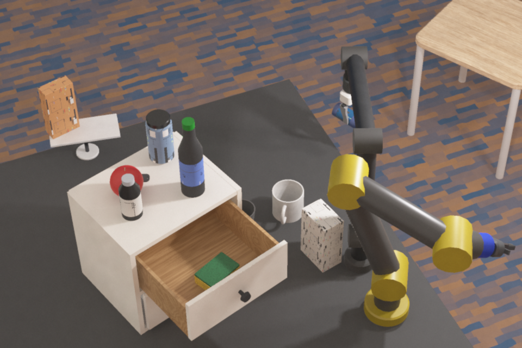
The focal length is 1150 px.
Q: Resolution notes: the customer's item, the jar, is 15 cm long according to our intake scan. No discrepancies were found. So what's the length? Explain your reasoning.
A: Physical size = 15.0 cm (given)
No estimate is needed, so the answer is 15.0 cm.
